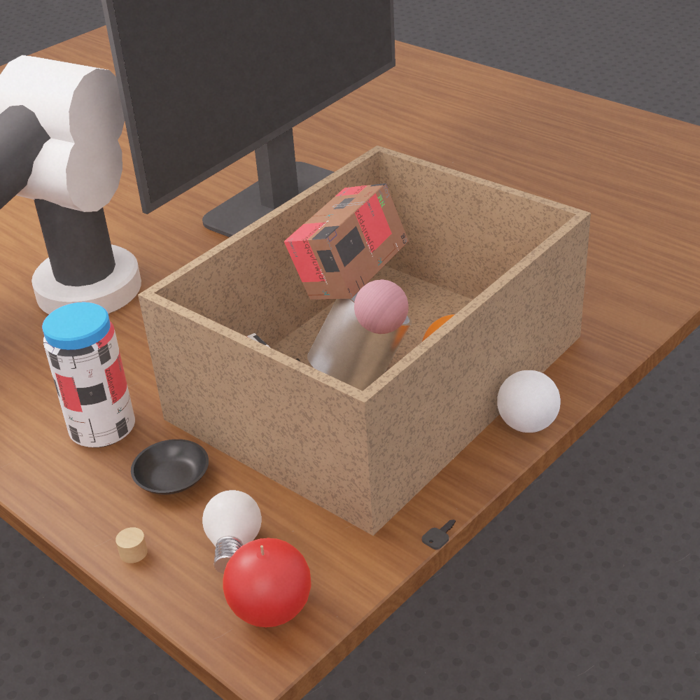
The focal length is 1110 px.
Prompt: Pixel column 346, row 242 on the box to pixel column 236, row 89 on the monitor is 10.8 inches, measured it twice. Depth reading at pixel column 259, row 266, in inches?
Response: 37.5

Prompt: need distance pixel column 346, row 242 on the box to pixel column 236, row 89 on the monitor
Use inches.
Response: 10.8

